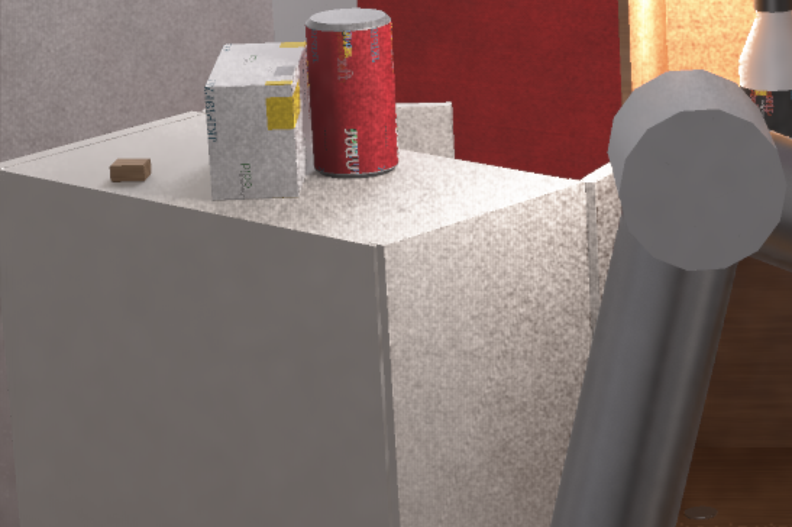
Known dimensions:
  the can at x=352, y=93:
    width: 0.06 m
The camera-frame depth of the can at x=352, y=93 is 2.74 m.
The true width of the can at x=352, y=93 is 0.06 m.
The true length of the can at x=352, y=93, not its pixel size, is 0.12 m.
